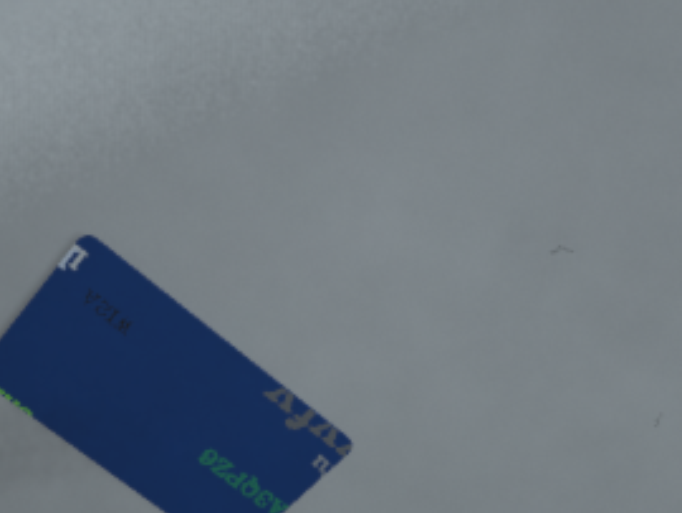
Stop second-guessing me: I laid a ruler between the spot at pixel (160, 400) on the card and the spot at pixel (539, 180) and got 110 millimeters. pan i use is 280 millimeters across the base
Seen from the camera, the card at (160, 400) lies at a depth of 197 millimeters.
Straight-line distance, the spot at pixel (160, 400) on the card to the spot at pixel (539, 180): 110 millimeters.
